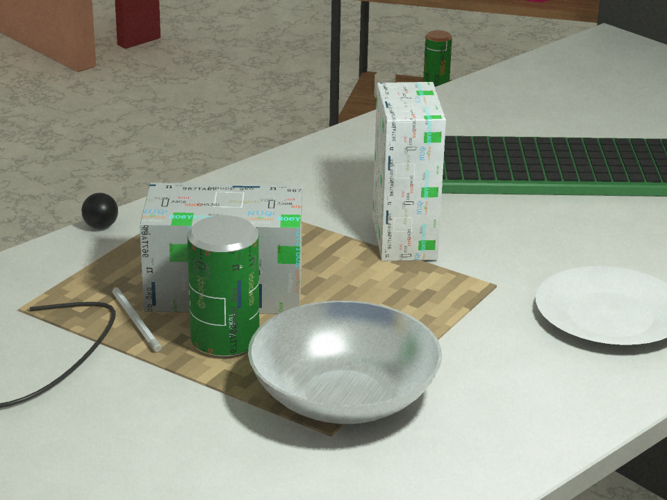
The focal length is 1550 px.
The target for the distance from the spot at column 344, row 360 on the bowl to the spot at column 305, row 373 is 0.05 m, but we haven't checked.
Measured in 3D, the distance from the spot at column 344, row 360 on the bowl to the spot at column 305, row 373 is 0.04 m.
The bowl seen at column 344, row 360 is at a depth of 1.45 m.
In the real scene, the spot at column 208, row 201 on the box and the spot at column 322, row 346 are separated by 0.19 m, point to point.
